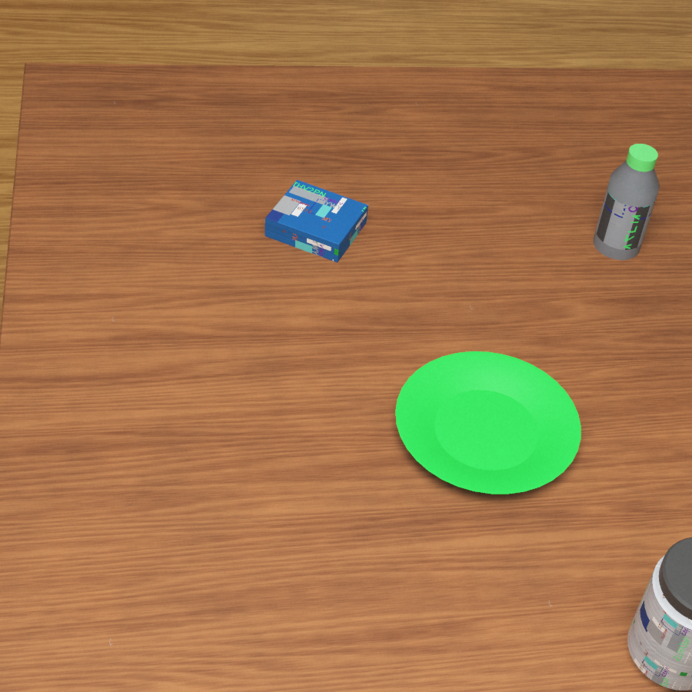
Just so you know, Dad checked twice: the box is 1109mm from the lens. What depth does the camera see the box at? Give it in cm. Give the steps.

Depth = 110.9 cm, as given
So the depth is 110.9 cm.
